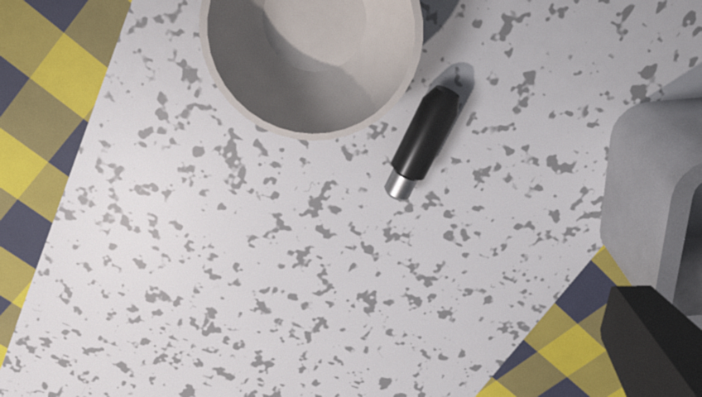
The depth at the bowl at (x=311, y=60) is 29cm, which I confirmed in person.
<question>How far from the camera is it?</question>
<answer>29cm</answer>
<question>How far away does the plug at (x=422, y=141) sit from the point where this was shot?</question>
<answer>around 29.4cm</answer>
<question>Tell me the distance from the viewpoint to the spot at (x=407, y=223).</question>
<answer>around 33.7cm</answer>
